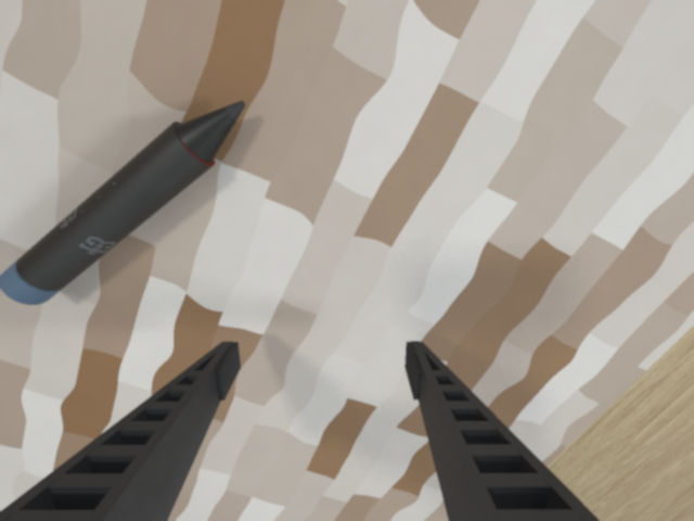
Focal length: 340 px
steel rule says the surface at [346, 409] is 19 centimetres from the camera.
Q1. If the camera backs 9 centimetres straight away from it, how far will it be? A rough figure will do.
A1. 28 centimetres

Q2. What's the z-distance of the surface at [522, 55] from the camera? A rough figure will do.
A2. 12 centimetres

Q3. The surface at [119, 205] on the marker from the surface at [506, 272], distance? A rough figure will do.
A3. 16 centimetres

